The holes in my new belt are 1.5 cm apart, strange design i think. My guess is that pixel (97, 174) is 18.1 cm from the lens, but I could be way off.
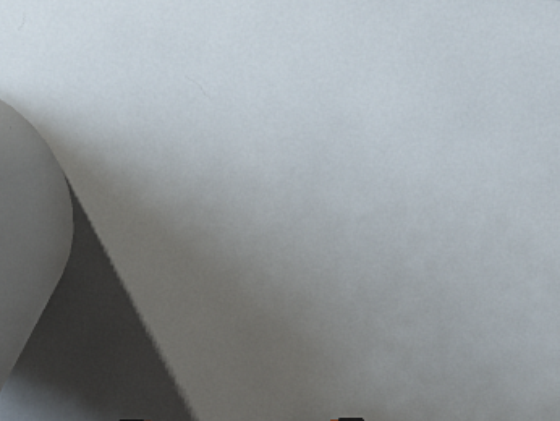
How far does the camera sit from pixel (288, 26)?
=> about 12.6 cm
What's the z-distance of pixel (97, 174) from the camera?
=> about 13.1 cm
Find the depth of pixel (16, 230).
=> about 9 cm
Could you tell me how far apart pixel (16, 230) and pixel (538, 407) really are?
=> about 13.3 cm
